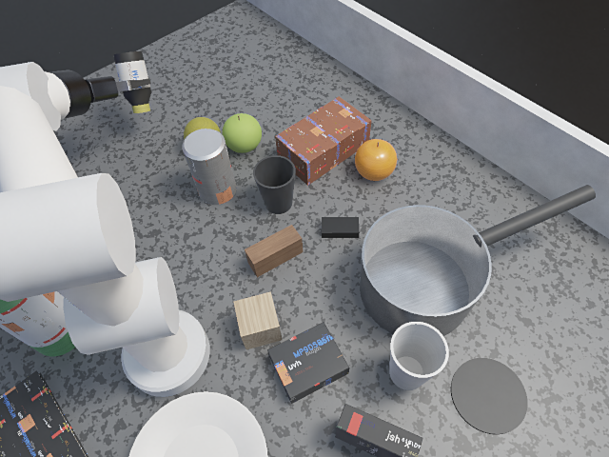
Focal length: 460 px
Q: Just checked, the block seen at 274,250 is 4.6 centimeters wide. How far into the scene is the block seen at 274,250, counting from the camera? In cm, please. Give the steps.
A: Real span ≈ 4.6 cm (from the question)
Edge pixels: (267, 237), (281, 263)
Span in the image = √((281 - 267)² + (263 - 237)²) = 30 px
Depth = focal length · real span / span in the image = 460 · 4.6 / 30 = 70.5 cm
